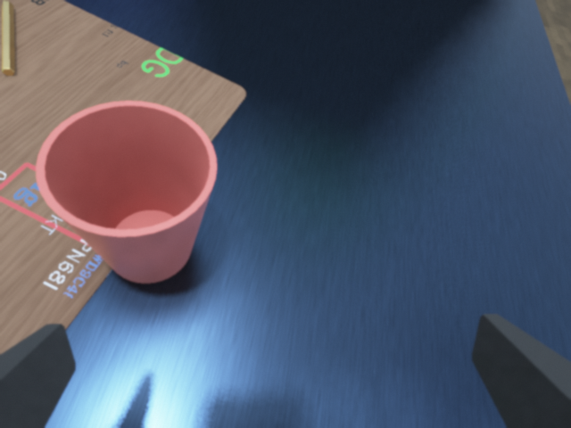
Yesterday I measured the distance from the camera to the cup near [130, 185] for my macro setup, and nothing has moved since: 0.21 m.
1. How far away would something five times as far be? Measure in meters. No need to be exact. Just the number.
1.05
